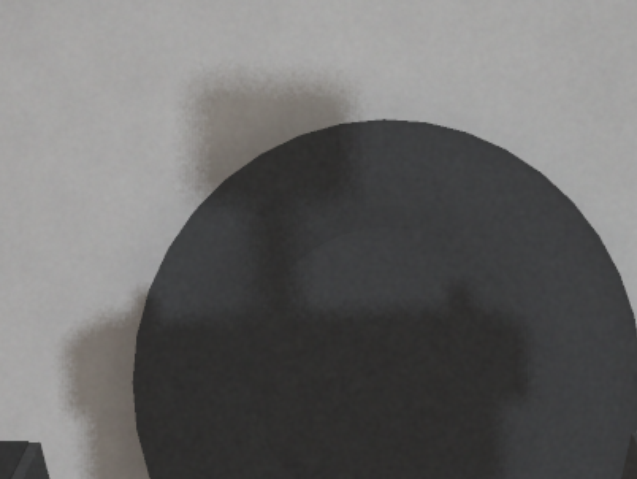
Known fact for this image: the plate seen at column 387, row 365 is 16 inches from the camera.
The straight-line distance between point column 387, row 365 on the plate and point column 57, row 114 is 9.2 inches.
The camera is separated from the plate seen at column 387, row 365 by 16 inches.
